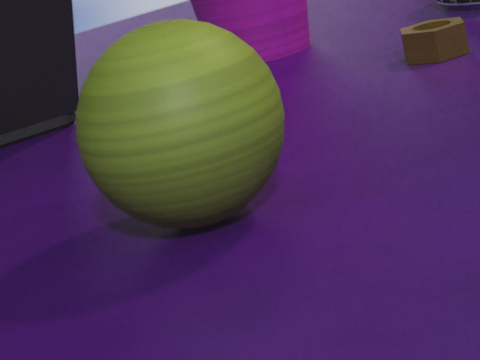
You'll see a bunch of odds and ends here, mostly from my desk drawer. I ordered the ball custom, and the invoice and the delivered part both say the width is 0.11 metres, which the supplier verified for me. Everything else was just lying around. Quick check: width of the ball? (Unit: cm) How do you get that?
True span = 11.0 cm (as stated)
There's nothing to calculate: the width is 11.0 cm.
